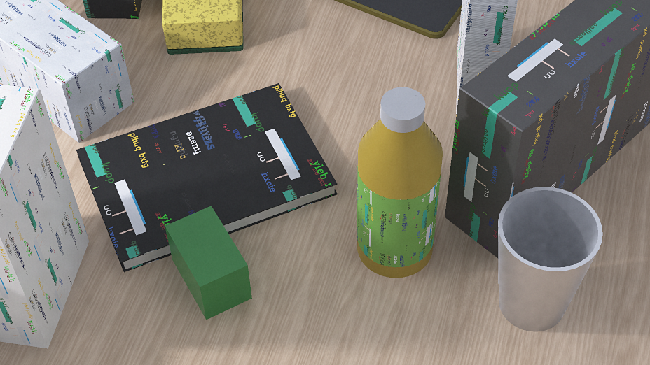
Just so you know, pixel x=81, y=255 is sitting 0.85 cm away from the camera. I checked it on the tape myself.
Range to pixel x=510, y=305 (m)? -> Approximately 0.792m.
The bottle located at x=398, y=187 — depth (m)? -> Depth: 0.751m.
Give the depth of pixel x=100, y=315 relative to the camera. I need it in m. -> Looks like 0.825m.
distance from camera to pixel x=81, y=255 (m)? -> I think there's been a mix-up: it looks like 0.853m, not 0.85 cm.
